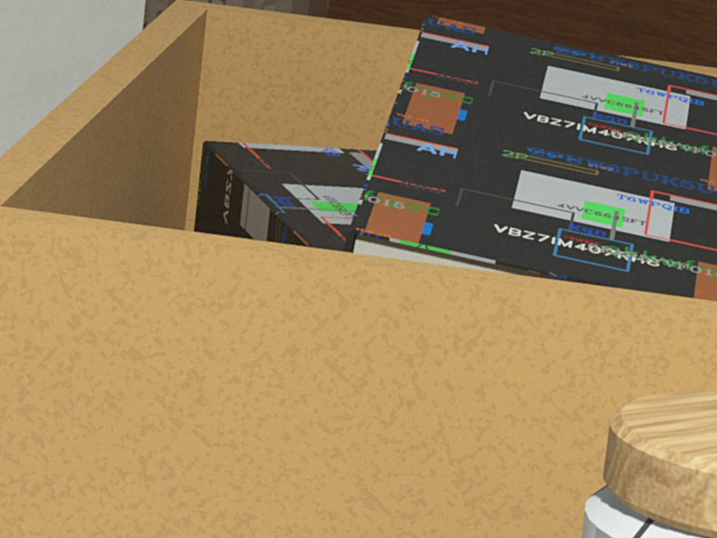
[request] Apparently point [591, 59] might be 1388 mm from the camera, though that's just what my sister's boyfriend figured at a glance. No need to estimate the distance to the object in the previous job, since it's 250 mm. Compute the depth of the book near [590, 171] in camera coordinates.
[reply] 1098 mm
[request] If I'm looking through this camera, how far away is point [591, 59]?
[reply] 1185 mm
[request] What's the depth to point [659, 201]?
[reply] 1085 mm
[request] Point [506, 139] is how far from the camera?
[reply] 1109 mm
